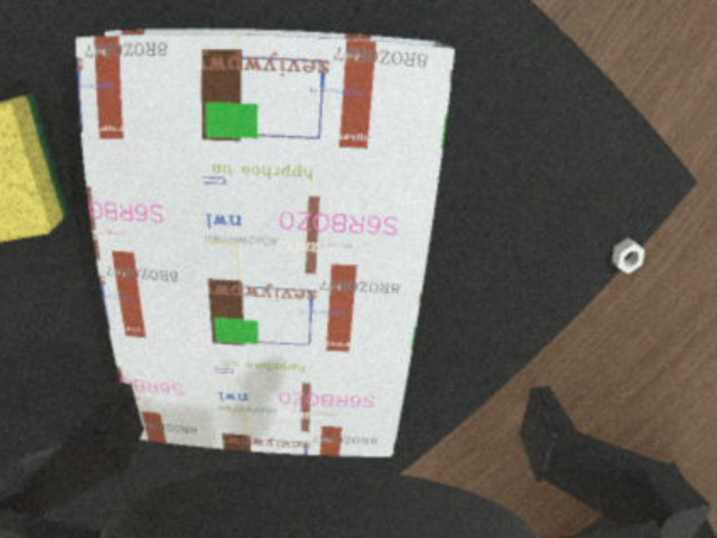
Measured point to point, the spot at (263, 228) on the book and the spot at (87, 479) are 5.5 inches apart.
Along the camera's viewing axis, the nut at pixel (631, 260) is 11.1 inches out.
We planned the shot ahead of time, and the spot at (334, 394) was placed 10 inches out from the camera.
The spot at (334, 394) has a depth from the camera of 10 inches.
